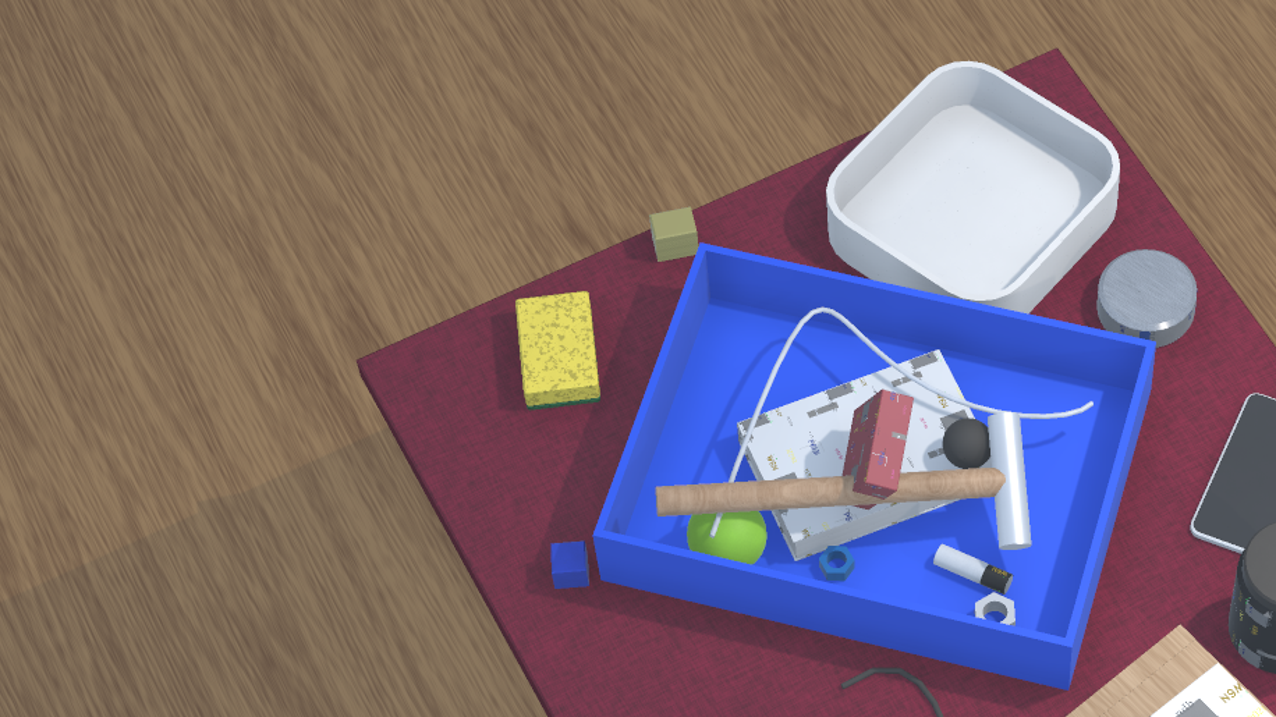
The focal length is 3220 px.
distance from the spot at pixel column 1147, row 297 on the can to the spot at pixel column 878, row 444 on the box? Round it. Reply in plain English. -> 32 cm
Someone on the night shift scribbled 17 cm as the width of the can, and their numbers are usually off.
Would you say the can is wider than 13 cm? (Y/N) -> N
